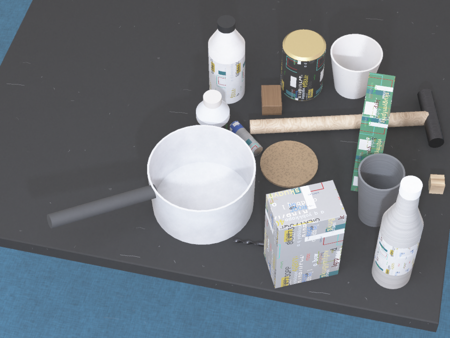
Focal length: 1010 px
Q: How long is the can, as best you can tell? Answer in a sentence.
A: I'd say 13 cm.
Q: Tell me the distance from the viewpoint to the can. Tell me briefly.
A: 170 cm, roughly.
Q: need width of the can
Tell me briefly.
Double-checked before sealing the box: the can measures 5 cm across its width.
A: 5 cm wide.
